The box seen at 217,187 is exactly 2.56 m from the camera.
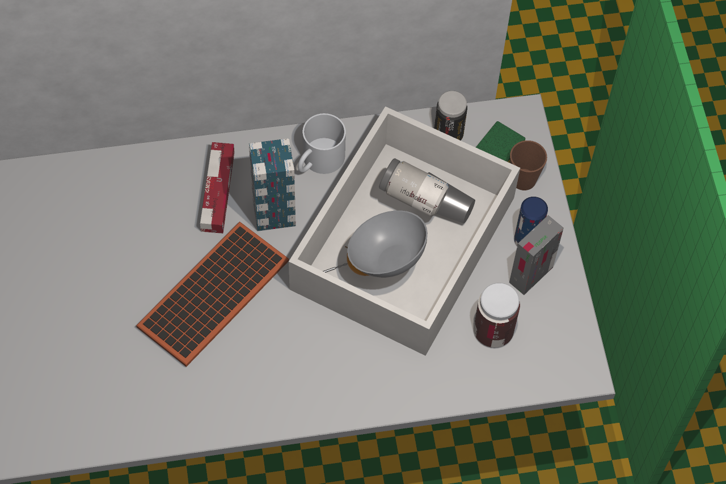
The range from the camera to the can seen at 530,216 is 2.46 m.
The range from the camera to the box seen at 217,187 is 2.56 m.
